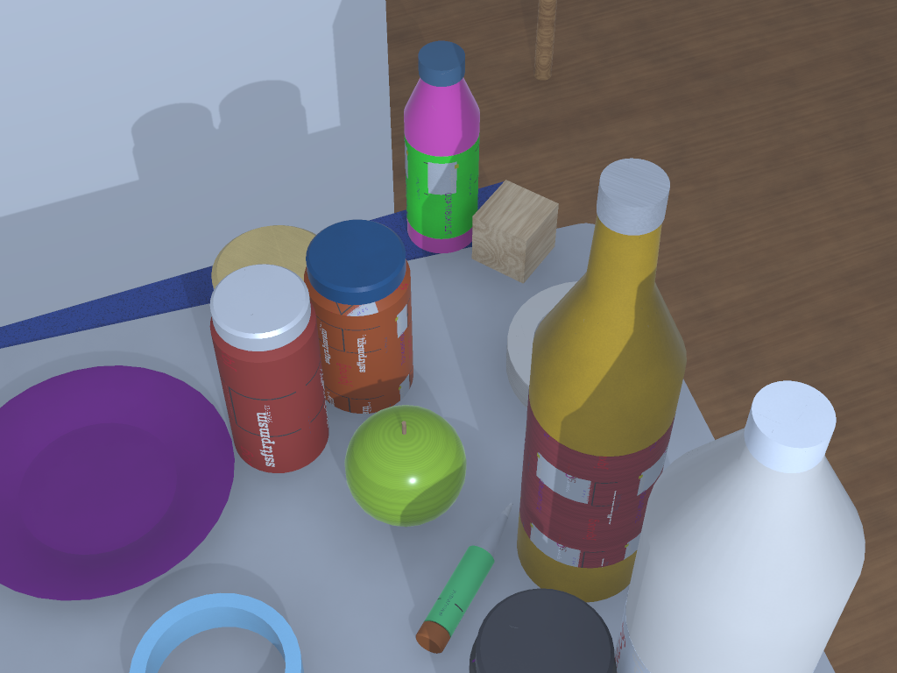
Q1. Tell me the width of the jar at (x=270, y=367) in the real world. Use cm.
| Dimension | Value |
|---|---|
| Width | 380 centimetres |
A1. That 380 centimetres doesn't fit this picture. I'd estimate 5.8 centimetres.

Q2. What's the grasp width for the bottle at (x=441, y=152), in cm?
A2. Somewhere near 4.9 centimetres.

